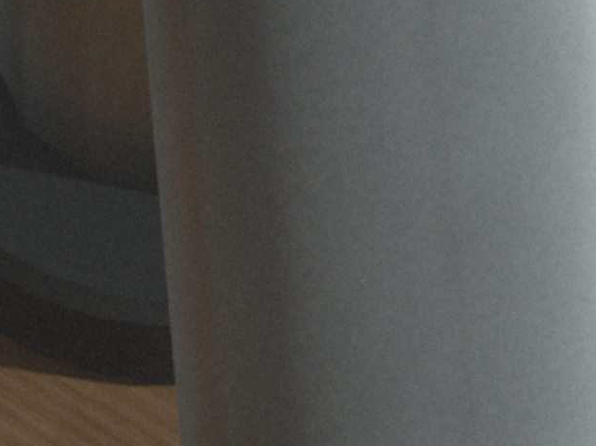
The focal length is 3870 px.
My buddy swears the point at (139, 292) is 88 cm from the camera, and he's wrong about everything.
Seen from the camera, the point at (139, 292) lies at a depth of 79.9 cm.
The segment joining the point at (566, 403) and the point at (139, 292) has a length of 35.2 cm.
